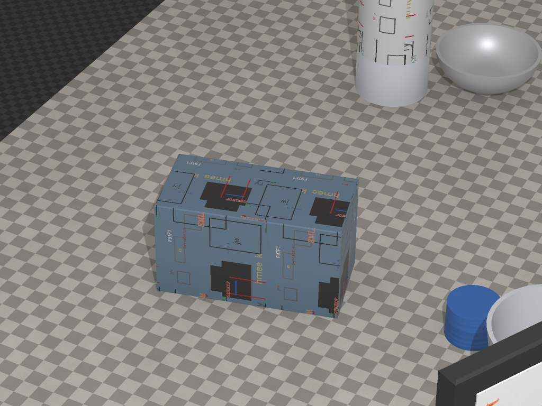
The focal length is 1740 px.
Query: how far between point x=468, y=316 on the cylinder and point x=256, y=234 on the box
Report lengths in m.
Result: 0.154 meters
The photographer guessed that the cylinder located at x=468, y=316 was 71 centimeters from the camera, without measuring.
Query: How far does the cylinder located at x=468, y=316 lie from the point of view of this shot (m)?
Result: 1.172 meters
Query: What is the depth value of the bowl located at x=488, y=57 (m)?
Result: 1.477 meters
